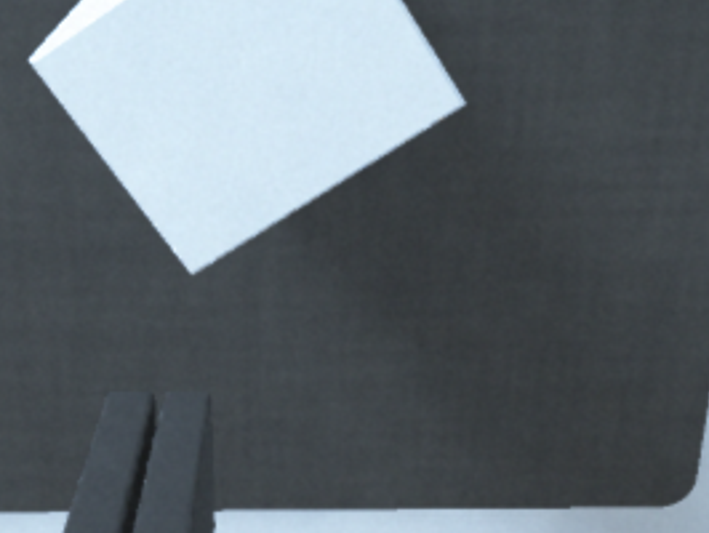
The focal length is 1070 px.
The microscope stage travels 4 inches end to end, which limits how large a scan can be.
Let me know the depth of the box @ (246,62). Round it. 7 inches.
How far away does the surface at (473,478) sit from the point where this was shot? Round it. 14 inches.
